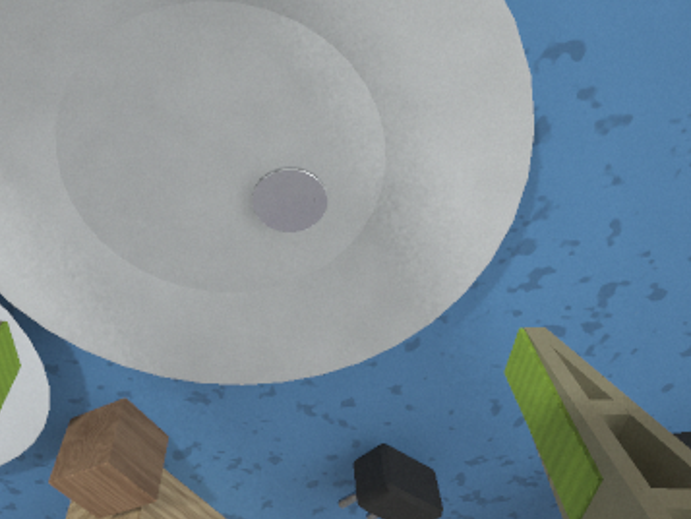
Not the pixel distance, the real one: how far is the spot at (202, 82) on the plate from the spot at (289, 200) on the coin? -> Roughly 4.8 centimeters in a straight line.
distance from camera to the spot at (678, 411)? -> It's 28.7 centimeters away.
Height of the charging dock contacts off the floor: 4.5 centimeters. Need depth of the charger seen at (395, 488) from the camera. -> Close to 27.2 centimeters.
